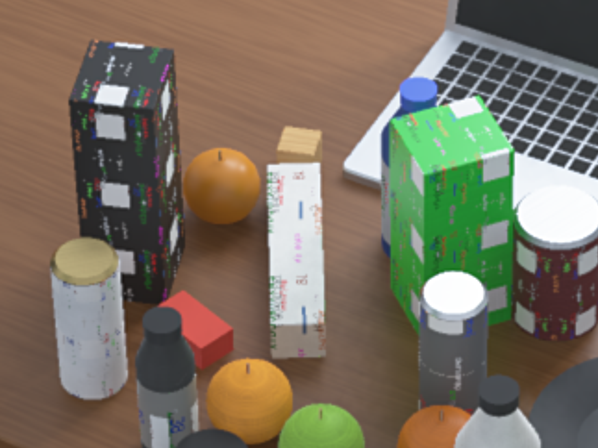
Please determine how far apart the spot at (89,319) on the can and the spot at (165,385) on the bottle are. 0.09 m
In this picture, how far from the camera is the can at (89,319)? 2.95 m
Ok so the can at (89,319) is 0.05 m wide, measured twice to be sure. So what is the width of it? 0.05 m
